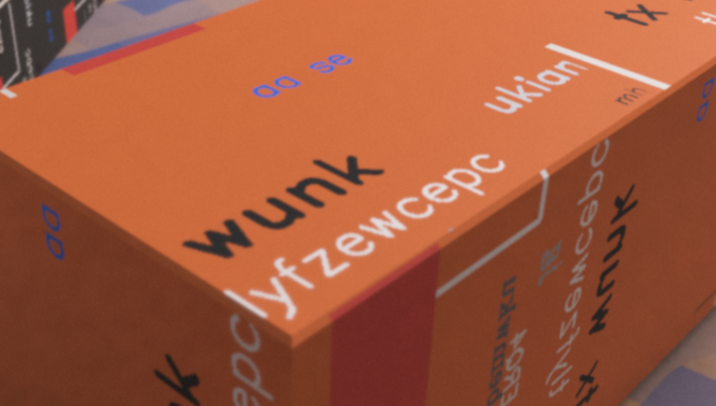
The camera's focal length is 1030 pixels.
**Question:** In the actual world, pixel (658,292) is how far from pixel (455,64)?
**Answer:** 6.6 cm

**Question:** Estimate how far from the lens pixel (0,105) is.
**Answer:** 15 cm

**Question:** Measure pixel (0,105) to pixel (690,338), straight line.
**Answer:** 15.6 cm

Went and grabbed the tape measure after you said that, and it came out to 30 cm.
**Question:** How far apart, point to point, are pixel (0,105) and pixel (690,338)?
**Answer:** 30 cm

